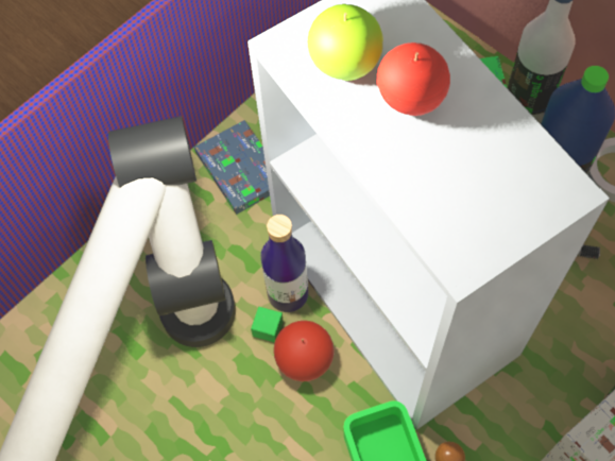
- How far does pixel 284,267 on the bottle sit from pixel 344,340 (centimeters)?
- roughly 18.1 centimeters
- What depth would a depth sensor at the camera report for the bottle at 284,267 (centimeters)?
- roughly 123.9 centimeters
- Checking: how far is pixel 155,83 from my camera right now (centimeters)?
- roughly 146.7 centimeters
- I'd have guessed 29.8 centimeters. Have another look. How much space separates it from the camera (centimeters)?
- roughly 146.7 centimeters
